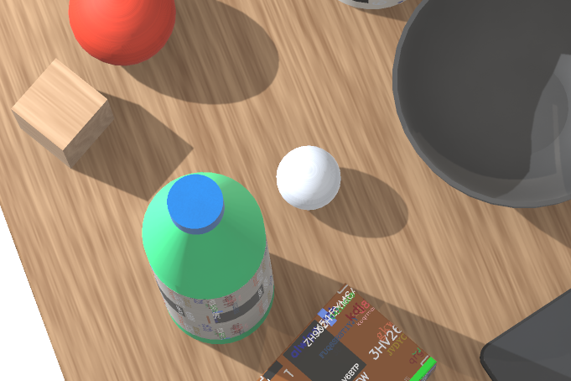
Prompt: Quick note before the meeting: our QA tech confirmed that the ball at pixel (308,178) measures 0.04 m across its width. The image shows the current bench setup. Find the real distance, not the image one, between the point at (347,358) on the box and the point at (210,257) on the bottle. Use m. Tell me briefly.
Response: 0.18 m

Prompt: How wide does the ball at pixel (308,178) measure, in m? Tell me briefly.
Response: Based on your figure, 0.04 m.

